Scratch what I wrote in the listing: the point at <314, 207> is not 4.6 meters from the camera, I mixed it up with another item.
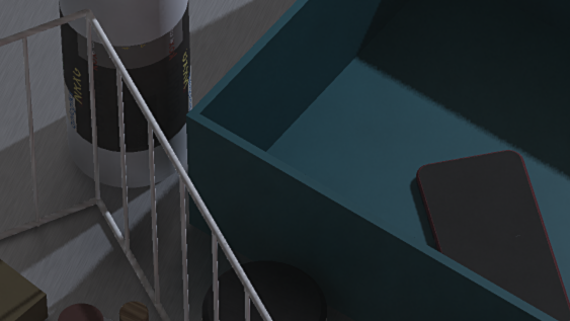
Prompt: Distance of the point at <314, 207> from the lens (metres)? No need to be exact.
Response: 3.4 meters.

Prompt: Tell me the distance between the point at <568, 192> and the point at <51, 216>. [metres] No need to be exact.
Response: 0.4 meters.

